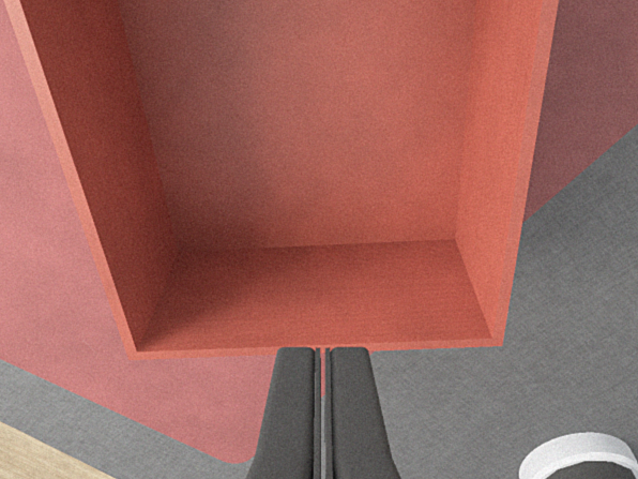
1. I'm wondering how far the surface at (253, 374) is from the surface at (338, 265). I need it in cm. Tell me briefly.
Roughly 13 cm in a straight line.
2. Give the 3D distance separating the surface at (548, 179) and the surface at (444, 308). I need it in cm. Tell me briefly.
Around 10 cm.
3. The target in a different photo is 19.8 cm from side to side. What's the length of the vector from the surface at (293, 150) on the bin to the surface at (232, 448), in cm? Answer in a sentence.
I'd say 26.4 cm.
